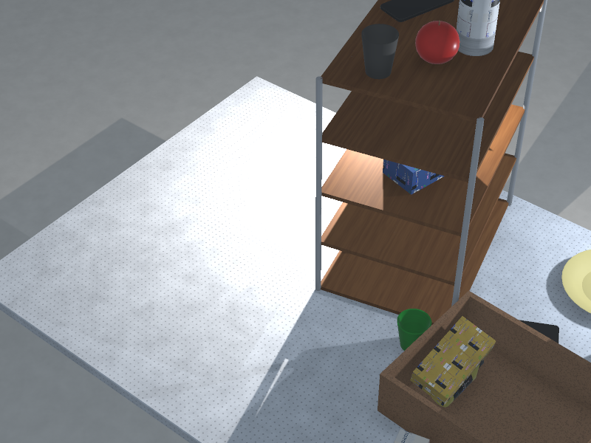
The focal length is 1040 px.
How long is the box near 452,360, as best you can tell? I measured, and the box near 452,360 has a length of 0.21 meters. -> 0.21 meters
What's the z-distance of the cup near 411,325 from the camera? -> 2.67 meters
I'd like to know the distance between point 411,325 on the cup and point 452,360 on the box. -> 0.22 meters
